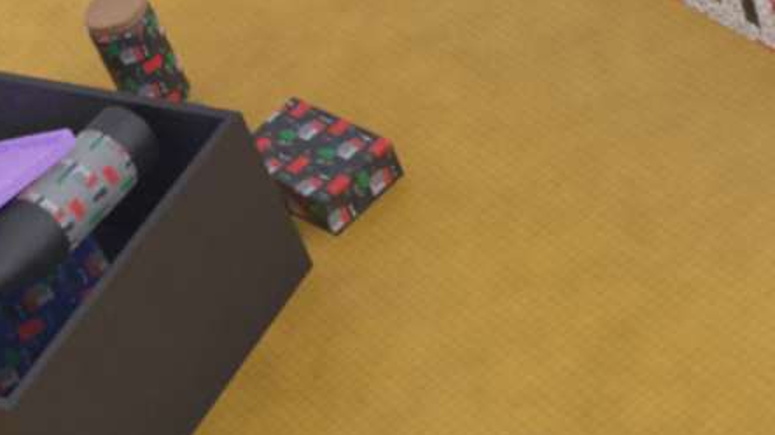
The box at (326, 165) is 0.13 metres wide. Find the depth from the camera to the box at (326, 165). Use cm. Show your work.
Actual size ≈ 13.0 cm, as given
Edges: (282, 196), (357, 126)
Apparent size = √((357 - 282)² + (196 - 126)²) = 103 px
Focal length ≈ 2470 px
Depth = focal length · actual size / apparent size = 2470 · 13.0 / 103 = 311.7 cm
